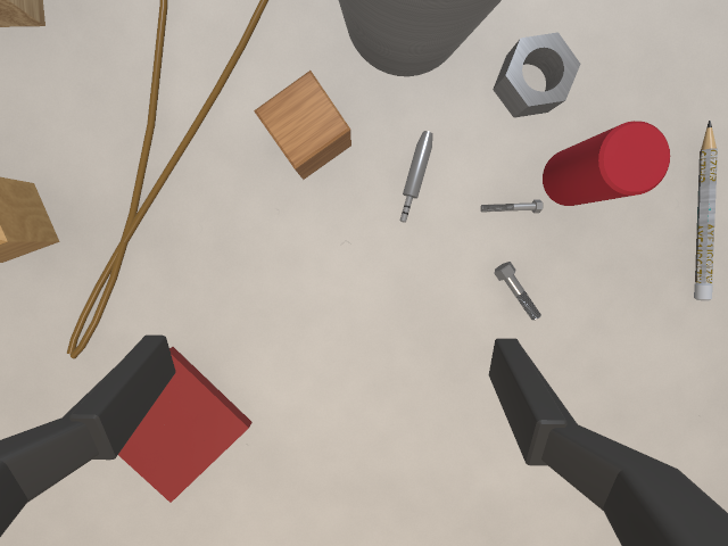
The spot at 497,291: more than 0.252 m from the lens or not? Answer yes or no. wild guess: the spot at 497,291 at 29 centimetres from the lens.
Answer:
no
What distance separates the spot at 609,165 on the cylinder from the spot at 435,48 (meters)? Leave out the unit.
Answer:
0.087
